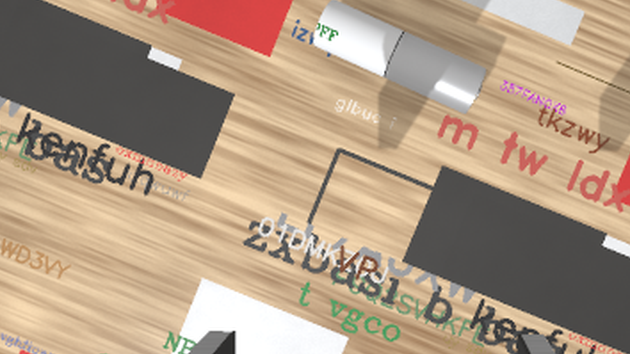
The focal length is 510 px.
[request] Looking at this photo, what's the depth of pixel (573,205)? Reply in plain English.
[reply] Pixel (573,205) is at a depth of 20.8 cm.
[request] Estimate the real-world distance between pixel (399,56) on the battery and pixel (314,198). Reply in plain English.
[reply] A string stretched from pixel (399,56) on the battery to pixel (314,198) would measure 7.5 cm.
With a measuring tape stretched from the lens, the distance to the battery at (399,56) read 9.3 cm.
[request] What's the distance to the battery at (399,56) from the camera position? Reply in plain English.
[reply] The camera sees the battery at (399,56) at a depth of 9.3 cm.
